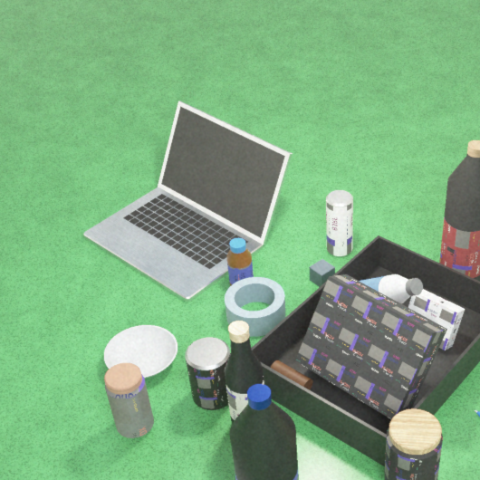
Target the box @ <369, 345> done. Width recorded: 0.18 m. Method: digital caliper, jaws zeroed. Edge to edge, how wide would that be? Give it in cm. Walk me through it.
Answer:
Physical size ≈ 18.0 cm, as given
There's nothing to calculate: the width is 18.0 cm.
